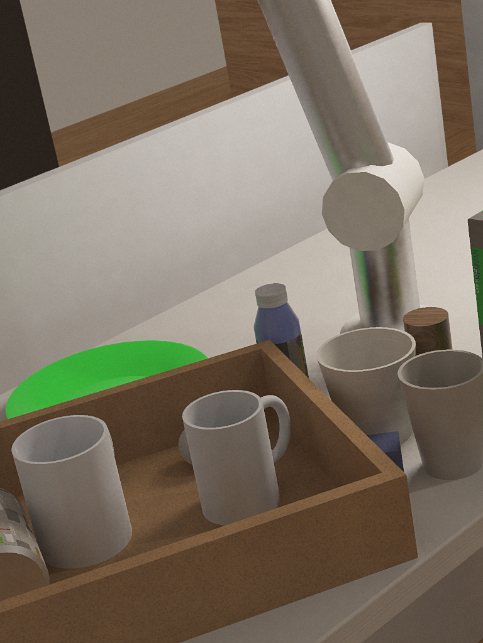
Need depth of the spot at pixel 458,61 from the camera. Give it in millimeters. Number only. 5053
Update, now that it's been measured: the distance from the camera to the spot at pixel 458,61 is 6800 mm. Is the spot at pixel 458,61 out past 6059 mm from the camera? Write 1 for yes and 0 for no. 1
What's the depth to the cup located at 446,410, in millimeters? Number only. 1441
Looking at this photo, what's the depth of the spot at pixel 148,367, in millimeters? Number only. 1882
